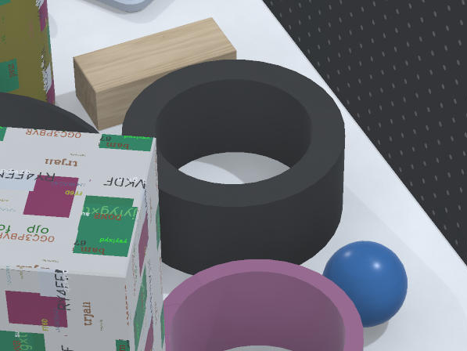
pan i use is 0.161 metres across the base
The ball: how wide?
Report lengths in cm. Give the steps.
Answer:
Distance ≈ 95.6 cm
Edges: (345, 246), (396, 312)
Size in the image = sqrt((396 - 345)^2 + (312 - 246)^2) = 83 px
Focal length ≈ 2090 px
Real size = distance * size in the image / focal length = 95.6 * 83 / 2090 = 3.8 cm
